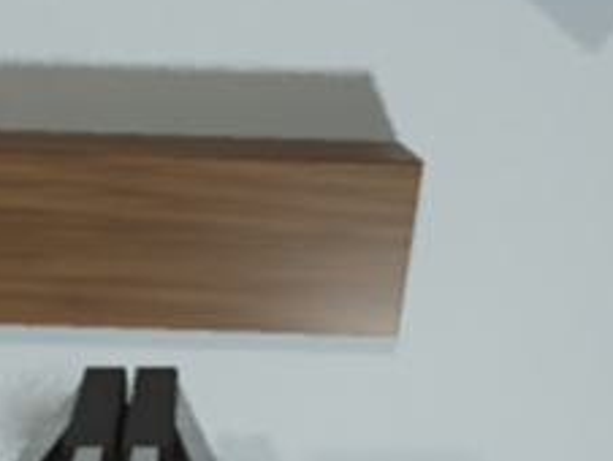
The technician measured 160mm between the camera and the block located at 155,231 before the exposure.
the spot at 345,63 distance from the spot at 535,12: 44mm
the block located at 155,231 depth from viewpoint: 160mm
